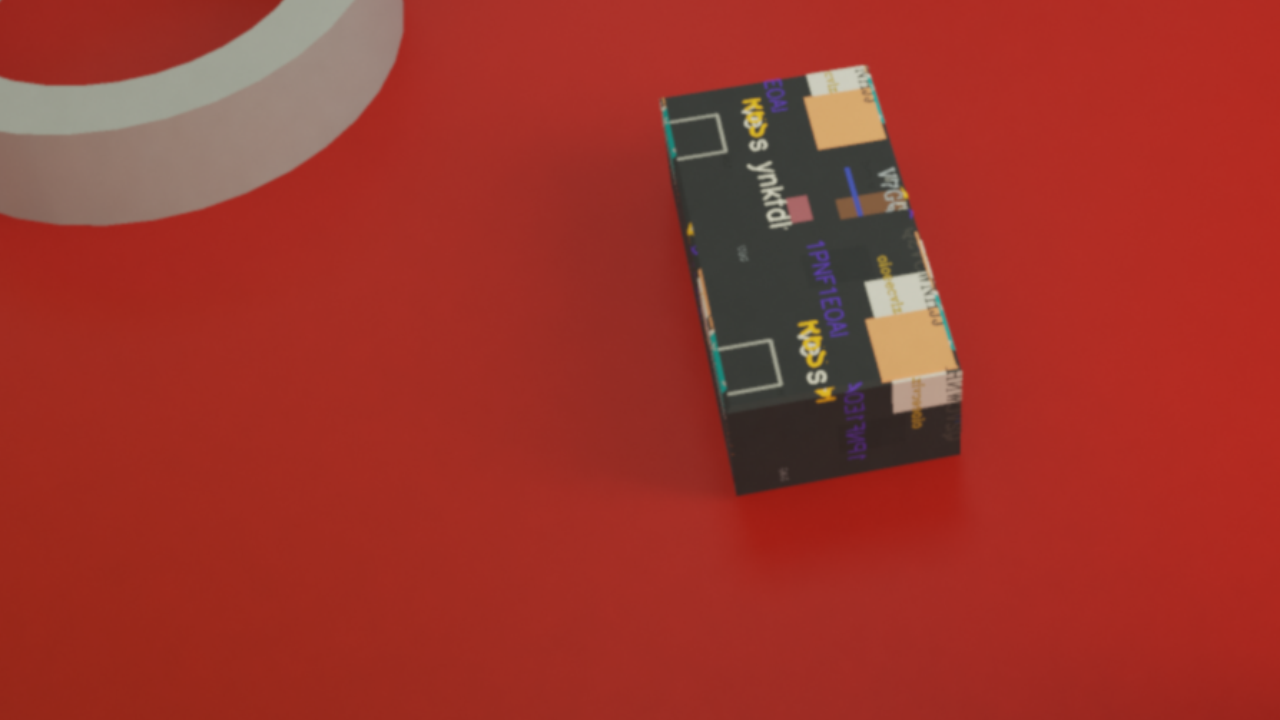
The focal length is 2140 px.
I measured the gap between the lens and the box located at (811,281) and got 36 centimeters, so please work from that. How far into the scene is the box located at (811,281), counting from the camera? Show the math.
Distance = 36.0 cm (from the question)
So the depth is 36.0 cm.
